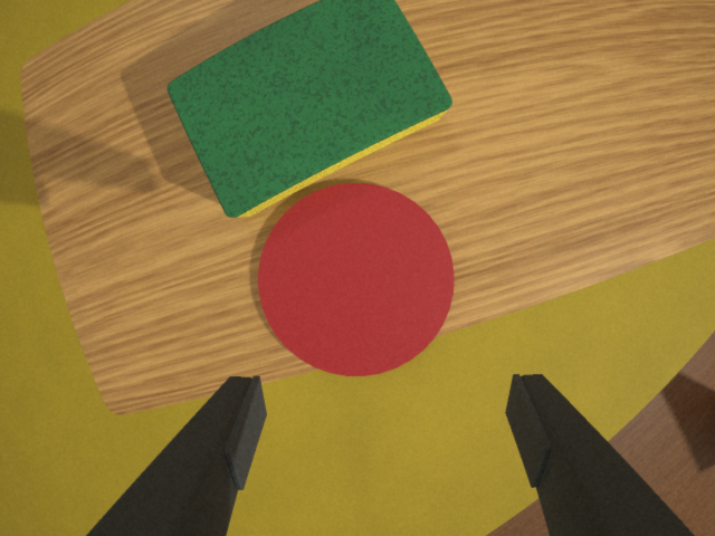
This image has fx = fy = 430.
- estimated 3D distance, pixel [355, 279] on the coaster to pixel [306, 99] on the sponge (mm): 92
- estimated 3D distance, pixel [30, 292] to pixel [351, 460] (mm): 231
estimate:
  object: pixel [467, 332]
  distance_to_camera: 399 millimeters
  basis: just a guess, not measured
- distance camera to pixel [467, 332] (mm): 229
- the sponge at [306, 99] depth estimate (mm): 181
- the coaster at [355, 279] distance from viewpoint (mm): 221
